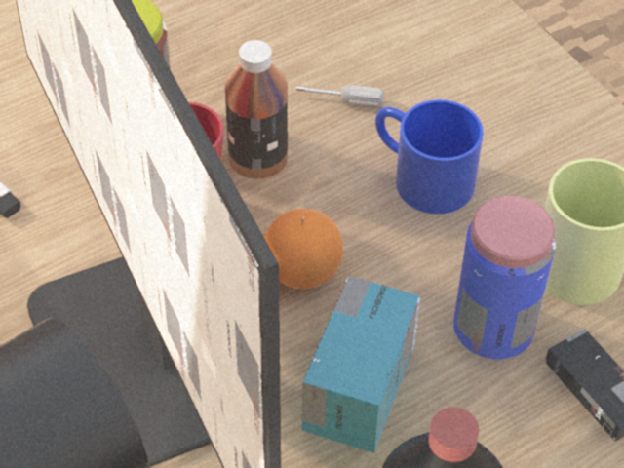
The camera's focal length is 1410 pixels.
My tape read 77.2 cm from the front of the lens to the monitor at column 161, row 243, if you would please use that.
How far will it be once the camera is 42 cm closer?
35.2 cm
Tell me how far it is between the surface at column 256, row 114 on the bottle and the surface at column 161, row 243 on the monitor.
28.3 cm
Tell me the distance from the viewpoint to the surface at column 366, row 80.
116.1 cm
